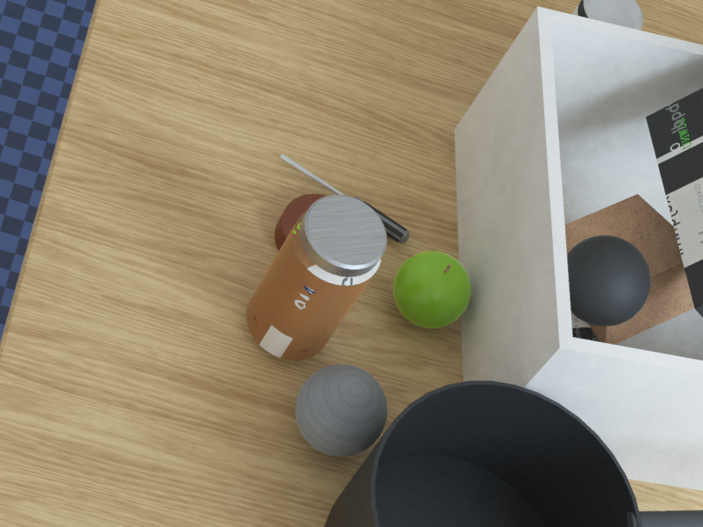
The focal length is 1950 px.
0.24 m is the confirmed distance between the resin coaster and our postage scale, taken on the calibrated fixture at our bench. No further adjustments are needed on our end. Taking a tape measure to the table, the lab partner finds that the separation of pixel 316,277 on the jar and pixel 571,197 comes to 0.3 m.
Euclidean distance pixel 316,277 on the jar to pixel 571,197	0.3 m
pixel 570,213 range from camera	1.4 m
